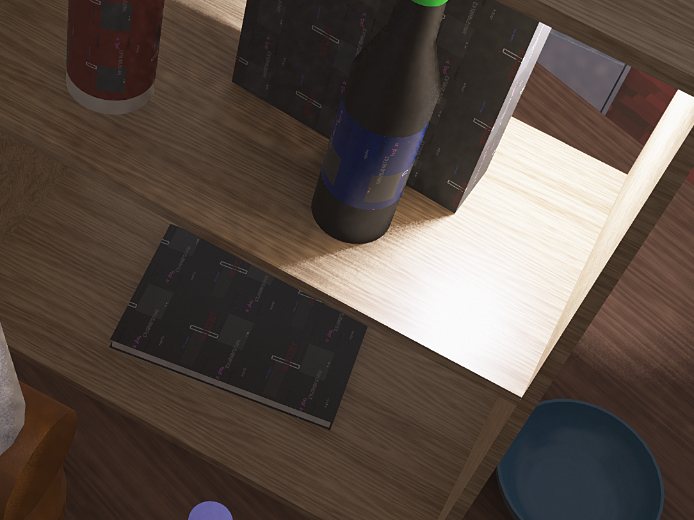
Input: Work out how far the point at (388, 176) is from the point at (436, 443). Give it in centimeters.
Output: 40 centimeters
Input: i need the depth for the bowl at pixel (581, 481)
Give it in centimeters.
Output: 116.9 centimeters
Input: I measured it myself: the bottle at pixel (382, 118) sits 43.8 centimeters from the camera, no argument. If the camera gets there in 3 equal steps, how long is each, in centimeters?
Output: 14.6 centimeters
